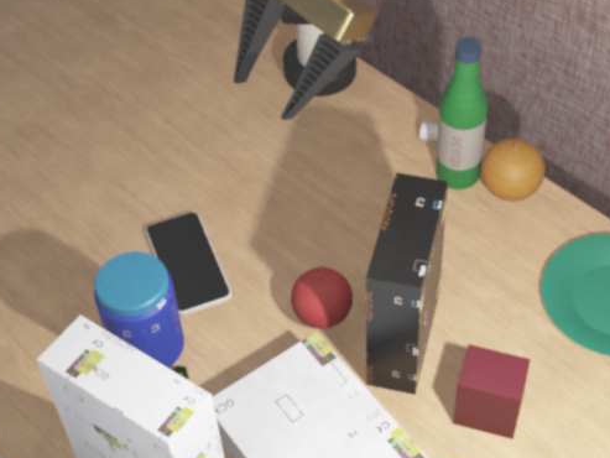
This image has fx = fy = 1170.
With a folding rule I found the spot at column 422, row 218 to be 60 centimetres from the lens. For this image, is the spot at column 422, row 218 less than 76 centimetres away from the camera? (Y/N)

Y

